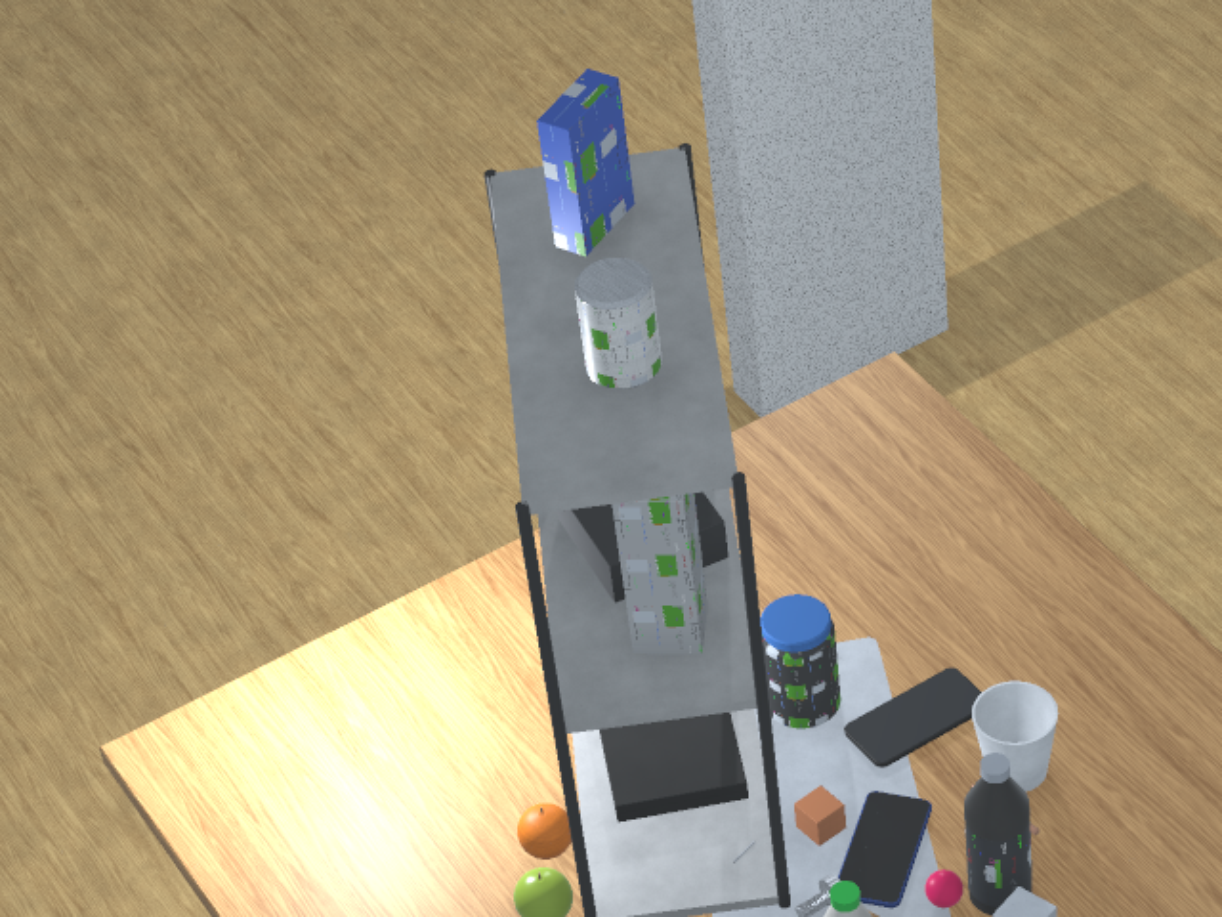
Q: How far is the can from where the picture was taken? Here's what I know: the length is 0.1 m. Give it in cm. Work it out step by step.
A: True size = 10.0 cm, as given
Edges: (610, 258), (626, 389)
Apparent size = sqrt((626 - 610)^2 + (389 - 258)^2) = 132 px
Focal length ≈ 3550 px
Depth = focal length * true size / apparent size = 3550 * 10.0 / 132 = 268.9 cm
